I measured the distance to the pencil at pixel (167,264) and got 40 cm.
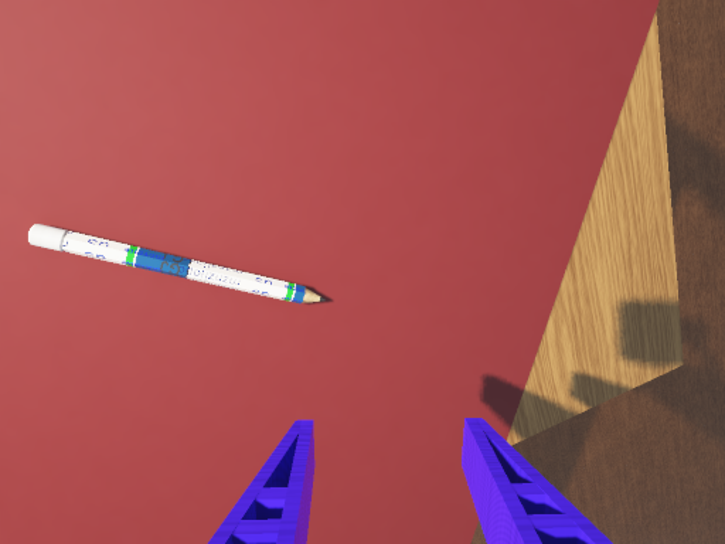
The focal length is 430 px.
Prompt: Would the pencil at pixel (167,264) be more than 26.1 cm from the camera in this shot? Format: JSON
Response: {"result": true}

